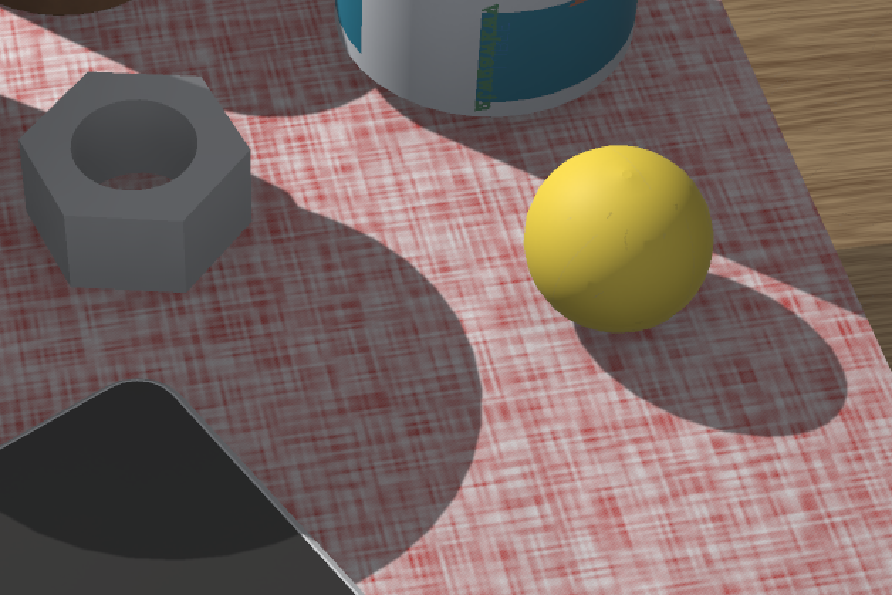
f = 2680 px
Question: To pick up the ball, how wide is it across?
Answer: 3.3 cm.

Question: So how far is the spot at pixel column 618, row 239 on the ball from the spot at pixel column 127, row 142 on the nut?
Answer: 10.3 cm.

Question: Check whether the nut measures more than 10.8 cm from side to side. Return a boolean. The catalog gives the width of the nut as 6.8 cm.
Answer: False

